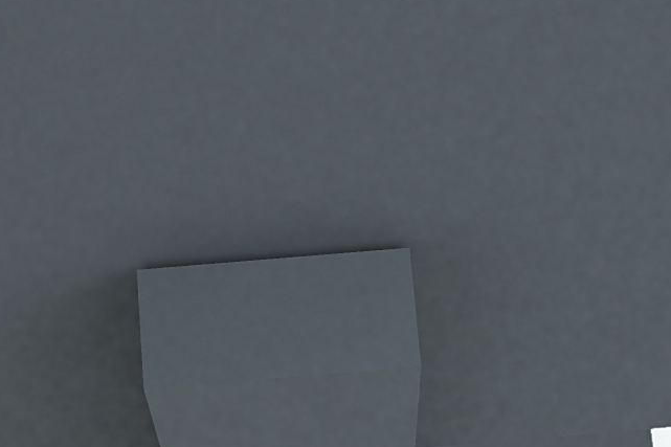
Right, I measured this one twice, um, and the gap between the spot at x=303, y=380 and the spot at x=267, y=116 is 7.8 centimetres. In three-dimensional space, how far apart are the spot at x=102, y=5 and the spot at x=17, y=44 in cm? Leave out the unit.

1.9

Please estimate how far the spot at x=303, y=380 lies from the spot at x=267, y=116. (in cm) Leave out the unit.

7.8

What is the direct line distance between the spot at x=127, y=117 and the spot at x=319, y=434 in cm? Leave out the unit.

12.6

